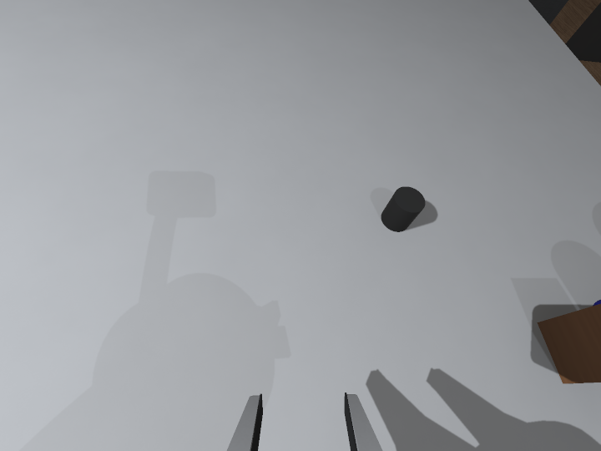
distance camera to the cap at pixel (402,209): 9 inches
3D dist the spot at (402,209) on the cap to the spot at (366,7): 15.2 inches
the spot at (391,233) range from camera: 10 inches
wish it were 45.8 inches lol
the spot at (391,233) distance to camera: 10 inches
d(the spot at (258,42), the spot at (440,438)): 16.7 inches
